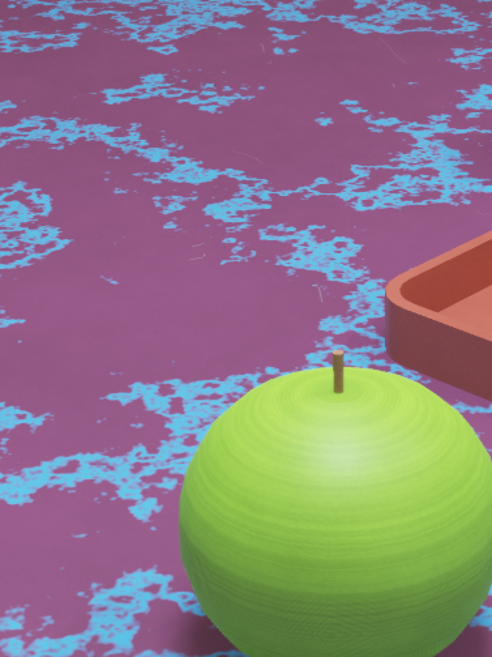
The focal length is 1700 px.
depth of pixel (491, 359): 53.2 cm.
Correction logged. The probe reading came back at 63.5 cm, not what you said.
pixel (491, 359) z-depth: 63.5 cm.
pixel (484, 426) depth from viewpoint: 62.6 cm.
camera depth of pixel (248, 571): 45.3 cm.
